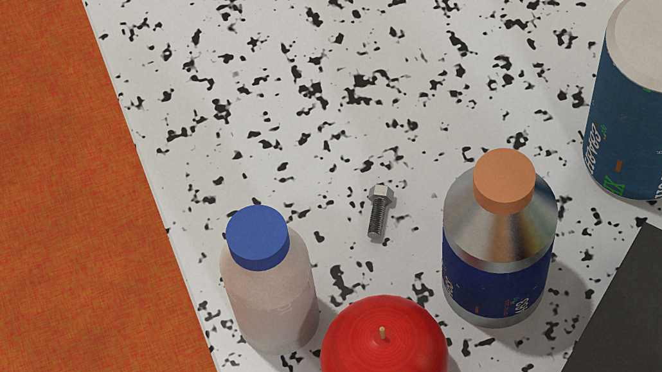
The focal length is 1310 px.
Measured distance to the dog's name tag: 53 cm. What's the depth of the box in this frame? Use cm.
67.8 cm
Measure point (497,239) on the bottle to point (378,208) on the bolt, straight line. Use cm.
12.4 cm
